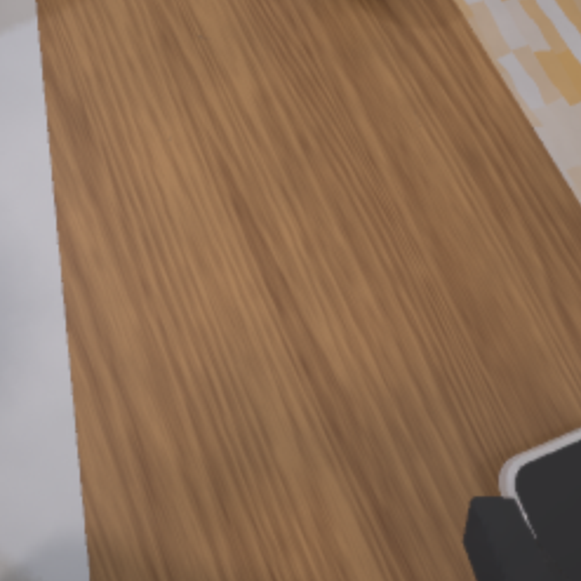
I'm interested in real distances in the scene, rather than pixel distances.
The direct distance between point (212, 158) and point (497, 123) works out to 5 in.
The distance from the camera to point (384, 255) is 8 in.
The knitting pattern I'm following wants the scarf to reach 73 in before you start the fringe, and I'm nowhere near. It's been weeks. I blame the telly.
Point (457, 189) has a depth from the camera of 9 in.
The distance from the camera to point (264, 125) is 9 in.
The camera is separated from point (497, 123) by 9 in.
